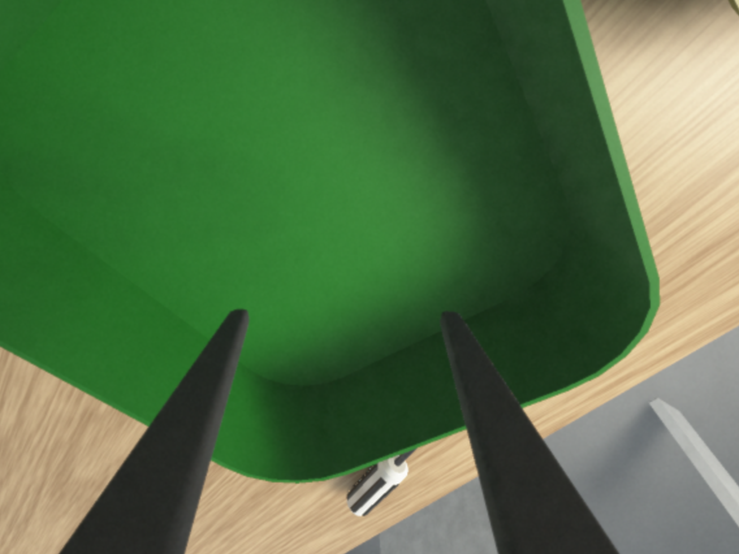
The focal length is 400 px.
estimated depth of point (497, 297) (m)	0.2
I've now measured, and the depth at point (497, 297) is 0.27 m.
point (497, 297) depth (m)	0.27
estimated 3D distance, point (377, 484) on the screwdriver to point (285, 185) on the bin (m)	0.299
